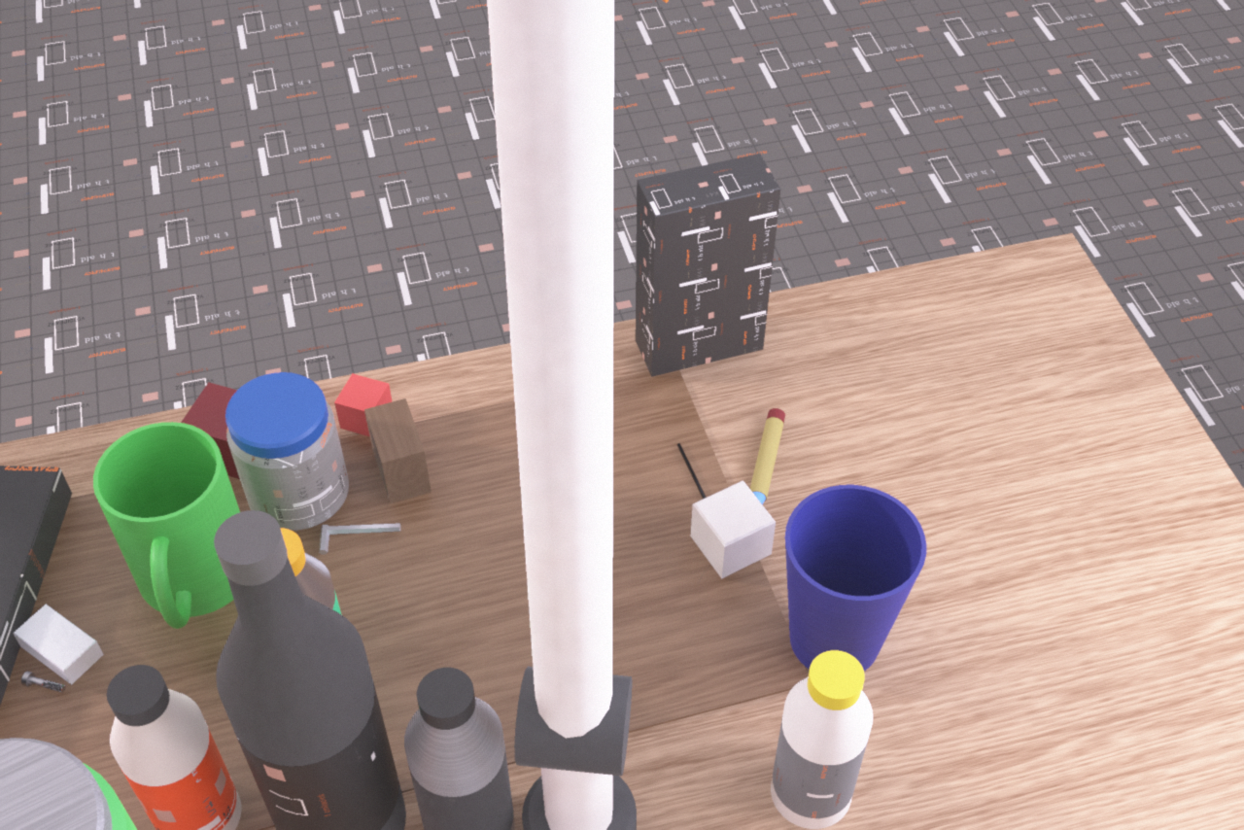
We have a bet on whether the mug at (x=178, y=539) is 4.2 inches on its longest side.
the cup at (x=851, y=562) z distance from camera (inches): 38.1
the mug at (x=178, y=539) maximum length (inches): 5.2
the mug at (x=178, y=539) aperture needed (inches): 3
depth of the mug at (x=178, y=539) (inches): 36.6
